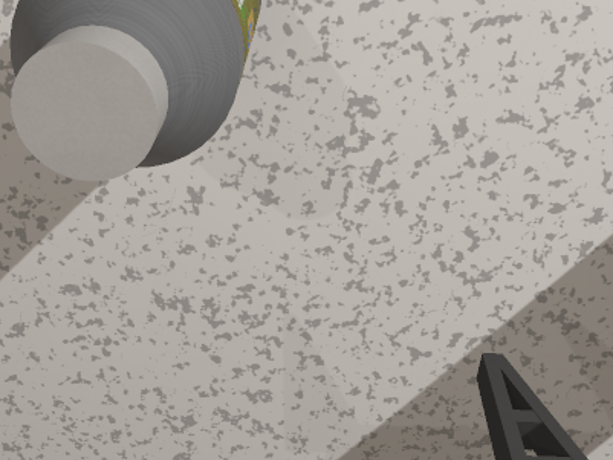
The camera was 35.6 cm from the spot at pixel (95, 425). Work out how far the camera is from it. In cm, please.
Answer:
35.6
